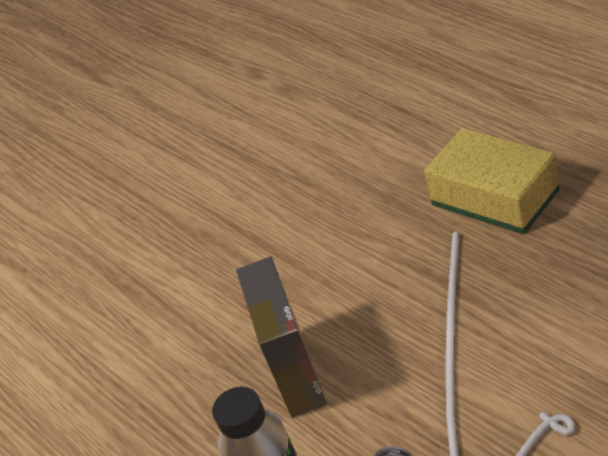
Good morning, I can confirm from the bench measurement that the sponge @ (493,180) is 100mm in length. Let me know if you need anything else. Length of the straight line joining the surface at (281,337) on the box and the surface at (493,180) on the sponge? Straight line: 228mm.
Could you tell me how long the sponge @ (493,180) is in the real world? It's 100mm long.
